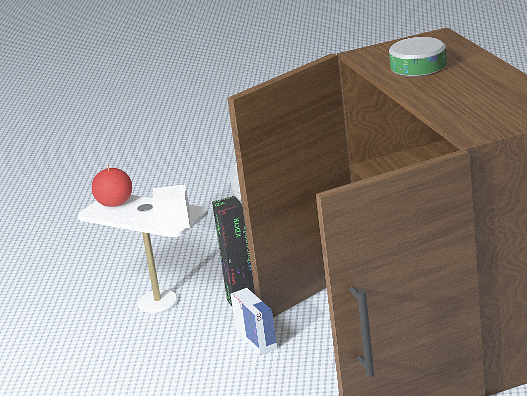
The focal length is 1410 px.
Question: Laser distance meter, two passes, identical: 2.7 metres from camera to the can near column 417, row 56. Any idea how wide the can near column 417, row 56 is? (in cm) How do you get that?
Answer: Depth ≈ 270.0 cm (your figure)
Opposite edges: (389, 59), (445, 54)
Apparent span = sqrt((445 - 389)^2 + (59 - 54)^2) = 56 px
True span = depth * apparent span / focal length = 270.0 * 56 / 1410 = 10.7 cm
